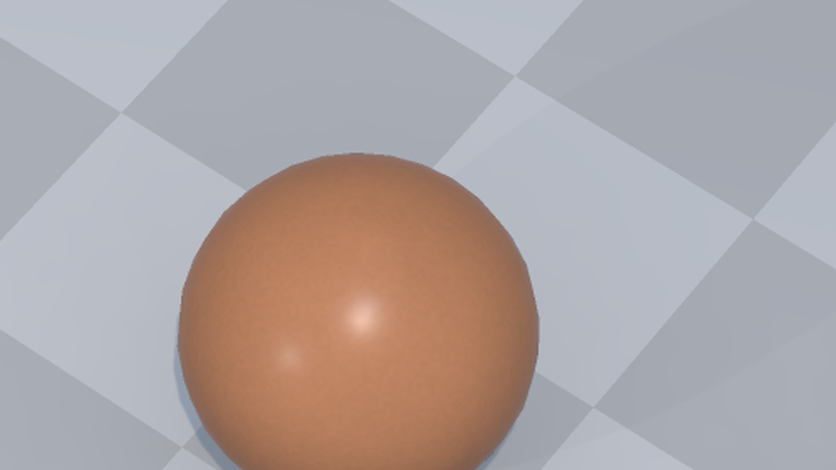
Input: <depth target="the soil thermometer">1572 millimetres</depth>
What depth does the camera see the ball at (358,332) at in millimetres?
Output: 576 millimeters
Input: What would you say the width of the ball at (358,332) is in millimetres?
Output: 42 millimeters
